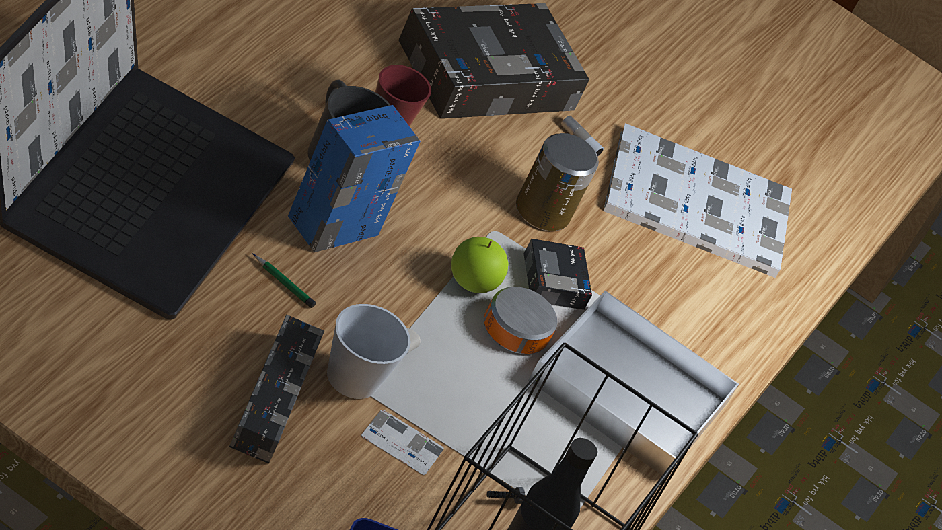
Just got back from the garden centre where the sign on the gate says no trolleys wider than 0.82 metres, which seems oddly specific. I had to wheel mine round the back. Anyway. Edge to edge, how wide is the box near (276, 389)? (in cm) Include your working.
Distance ≈ 307.8 cm
Opposite edges: (258, 380), (297, 397)
Span in pixels = √((297 - 258)² + (397 - 380)²) = 43 px
Focal length ≈ 2740 px
Physical span = distance × span in pixels / focal length = 307.8 × 43 / 2740 = 4.8 cm
